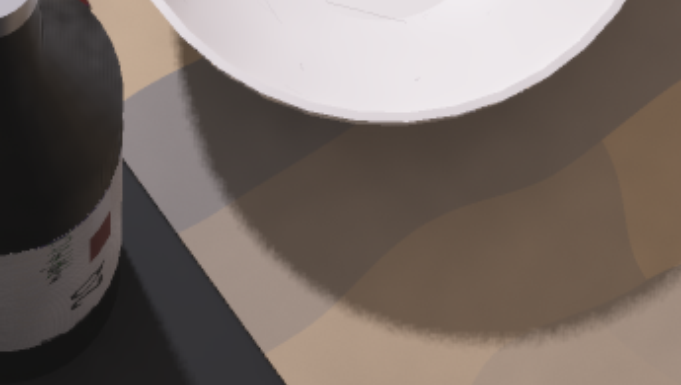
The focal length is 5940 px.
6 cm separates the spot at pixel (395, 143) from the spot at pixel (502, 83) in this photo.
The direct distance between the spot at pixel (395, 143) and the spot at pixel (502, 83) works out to 6 cm.
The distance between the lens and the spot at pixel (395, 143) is 220 cm.
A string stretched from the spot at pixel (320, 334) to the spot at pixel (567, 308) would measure 9 cm.
